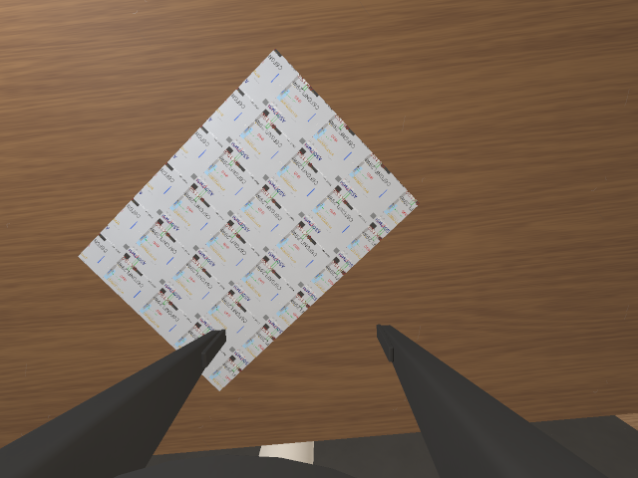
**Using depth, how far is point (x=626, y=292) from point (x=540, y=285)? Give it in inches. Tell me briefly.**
approx 3.5in

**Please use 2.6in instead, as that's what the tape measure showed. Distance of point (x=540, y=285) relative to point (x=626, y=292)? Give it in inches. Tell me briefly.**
2.6in

